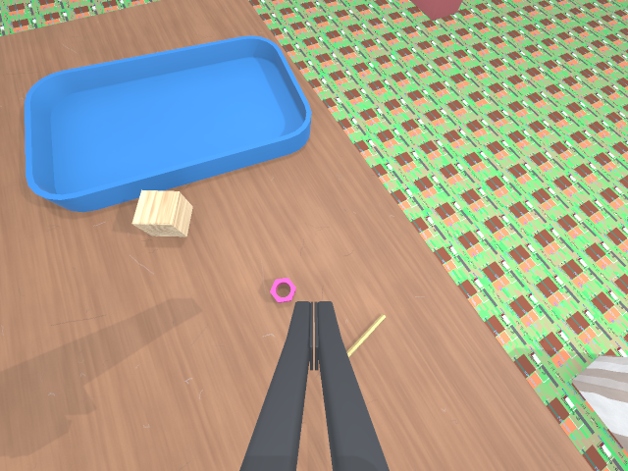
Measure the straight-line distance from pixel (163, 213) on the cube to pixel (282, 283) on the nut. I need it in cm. Just about 11.4 cm.
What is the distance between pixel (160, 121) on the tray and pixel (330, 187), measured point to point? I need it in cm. Just about 20.2 cm.
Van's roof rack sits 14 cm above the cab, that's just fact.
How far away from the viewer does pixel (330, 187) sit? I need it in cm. The depth is 25.3 cm.
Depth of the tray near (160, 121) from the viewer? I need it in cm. Estimated at 26.7 cm.
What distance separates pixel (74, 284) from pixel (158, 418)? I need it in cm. 13.3 cm
